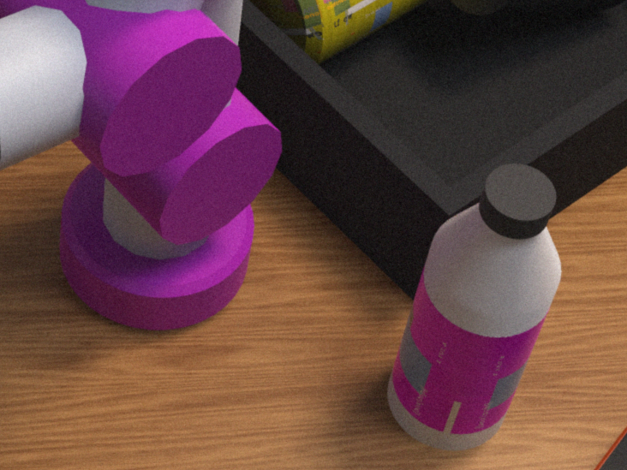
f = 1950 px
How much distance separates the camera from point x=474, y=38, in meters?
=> 1.08
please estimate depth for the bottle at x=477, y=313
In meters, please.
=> 0.83
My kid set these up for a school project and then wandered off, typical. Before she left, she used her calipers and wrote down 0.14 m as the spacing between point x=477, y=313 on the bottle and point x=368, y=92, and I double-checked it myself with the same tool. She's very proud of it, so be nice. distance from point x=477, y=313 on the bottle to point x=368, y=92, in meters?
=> 0.14
